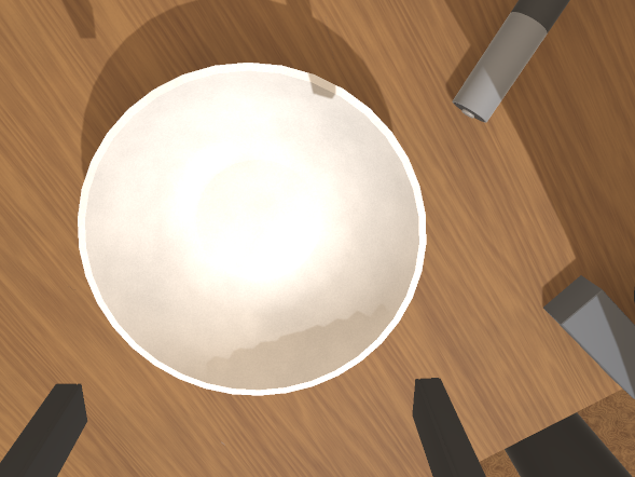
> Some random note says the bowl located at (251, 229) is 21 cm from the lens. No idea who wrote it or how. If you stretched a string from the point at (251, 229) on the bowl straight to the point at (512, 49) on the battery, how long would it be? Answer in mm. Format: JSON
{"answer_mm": 141}
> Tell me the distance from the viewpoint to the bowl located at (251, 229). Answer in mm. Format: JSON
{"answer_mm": 256}
